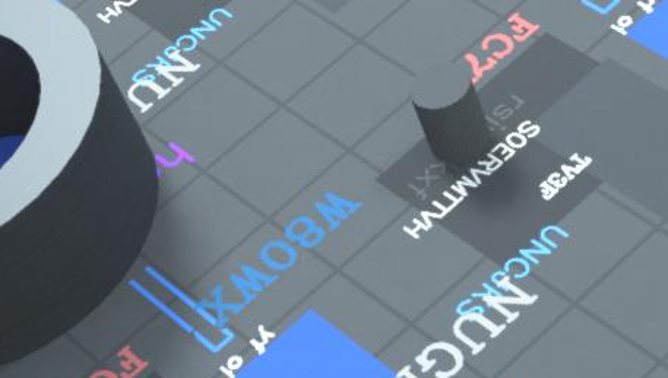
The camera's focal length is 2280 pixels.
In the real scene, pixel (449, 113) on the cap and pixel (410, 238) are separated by 0.04 meters, point to point.
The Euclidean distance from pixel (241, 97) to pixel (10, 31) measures 0.07 meters.
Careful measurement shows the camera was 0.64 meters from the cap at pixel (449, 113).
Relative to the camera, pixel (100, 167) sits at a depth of 0.65 meters.
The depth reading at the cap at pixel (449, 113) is 0.64 meters.
